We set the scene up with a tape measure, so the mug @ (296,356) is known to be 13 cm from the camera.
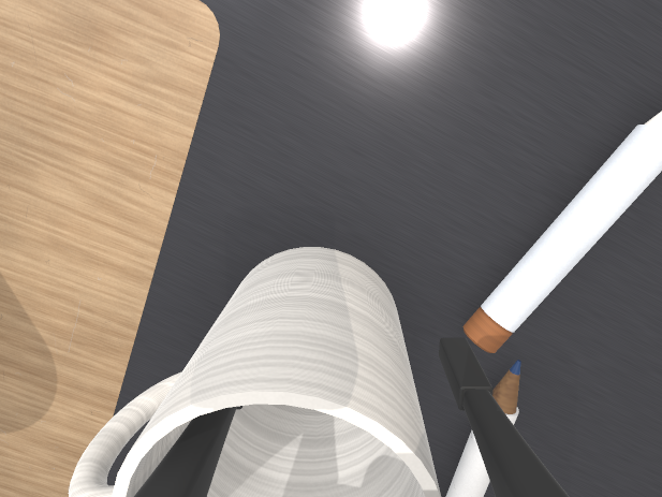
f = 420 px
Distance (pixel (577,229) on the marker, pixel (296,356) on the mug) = 16 cm
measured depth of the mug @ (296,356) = 13 cm
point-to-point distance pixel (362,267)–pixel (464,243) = 6 cm
